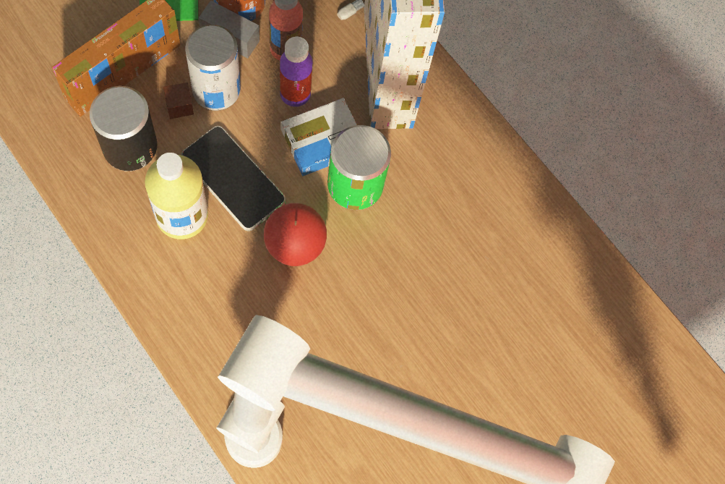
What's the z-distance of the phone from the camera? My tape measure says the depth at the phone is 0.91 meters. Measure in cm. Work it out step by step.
Depth = 91.0 cm (as stated)
No estimate is needed, so the answer is 91.0 cm.
